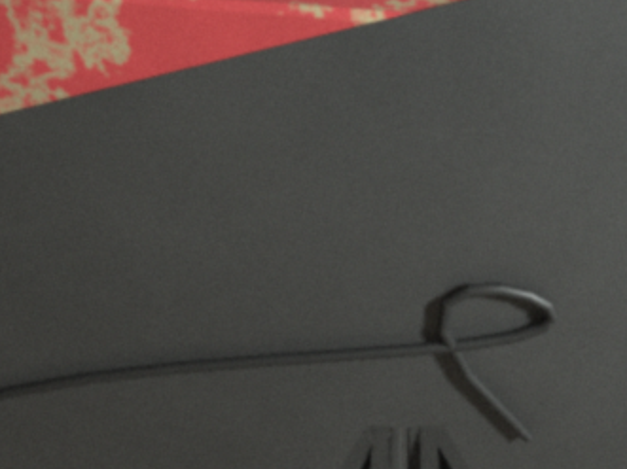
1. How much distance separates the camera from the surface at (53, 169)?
I'd say 7.6 inches.
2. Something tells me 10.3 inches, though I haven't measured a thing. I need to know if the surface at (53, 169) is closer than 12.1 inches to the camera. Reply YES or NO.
YES.
